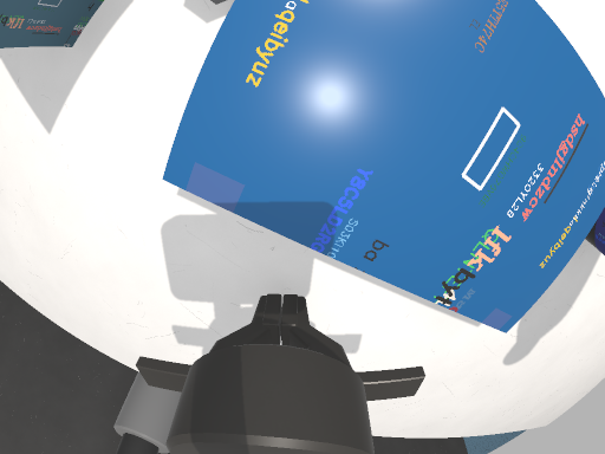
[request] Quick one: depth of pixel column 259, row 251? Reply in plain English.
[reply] Around 5.4 inches.
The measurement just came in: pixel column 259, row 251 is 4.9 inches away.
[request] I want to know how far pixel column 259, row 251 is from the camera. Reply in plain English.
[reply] From what you told me, 4.9 inches.
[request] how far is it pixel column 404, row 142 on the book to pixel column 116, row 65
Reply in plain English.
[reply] I get 4.6 inches.
